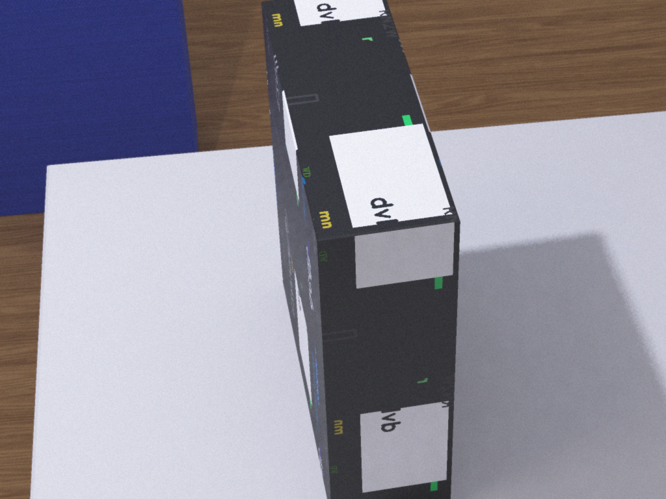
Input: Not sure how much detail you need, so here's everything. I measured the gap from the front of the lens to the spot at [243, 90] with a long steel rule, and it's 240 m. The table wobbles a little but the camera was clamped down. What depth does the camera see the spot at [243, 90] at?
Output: It looks closer to 241.1 cm, so I'd double-check that 240 m.
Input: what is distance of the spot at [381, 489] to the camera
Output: Maybe 74 cm.
